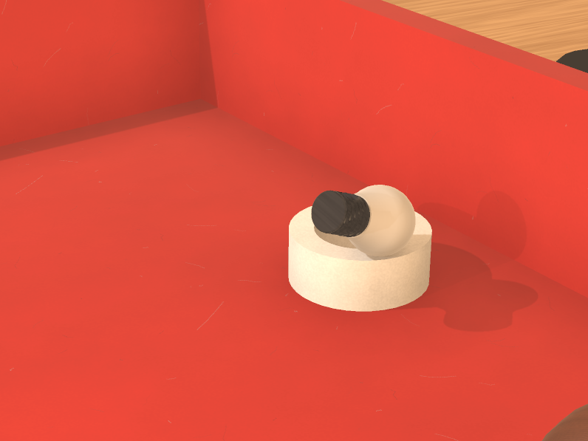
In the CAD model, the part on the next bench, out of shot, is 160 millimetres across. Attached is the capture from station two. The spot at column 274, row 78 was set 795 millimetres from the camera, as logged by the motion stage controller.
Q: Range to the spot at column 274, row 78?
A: In camera coordinates, the spot at column 274, row 78 has a depth of 795 millimetres.
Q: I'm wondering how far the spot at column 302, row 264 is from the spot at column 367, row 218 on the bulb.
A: A straight line from the spot at column 367, row 218 on the bulb to the spot at column 302, row 264 would be 53 millimetres long.
